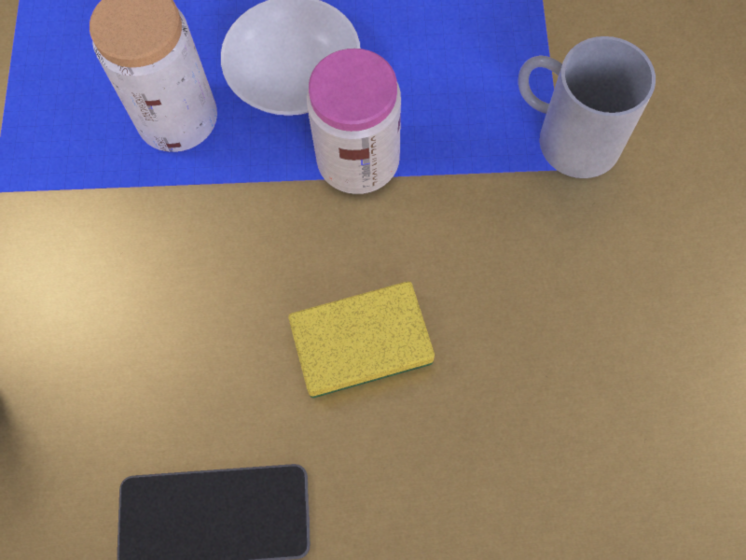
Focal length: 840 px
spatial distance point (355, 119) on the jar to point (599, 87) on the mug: 25.7 cm
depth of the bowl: 85.6 cm
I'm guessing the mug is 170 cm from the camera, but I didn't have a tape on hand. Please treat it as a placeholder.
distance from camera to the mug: 79.1 cm
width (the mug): 10.5 cm
